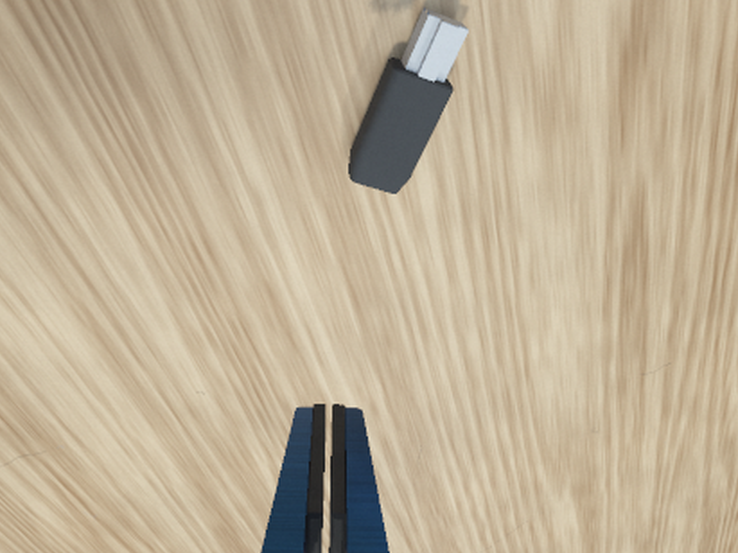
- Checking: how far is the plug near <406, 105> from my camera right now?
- 16.1 centimeters
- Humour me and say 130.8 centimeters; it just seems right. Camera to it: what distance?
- 16.1 centimeters
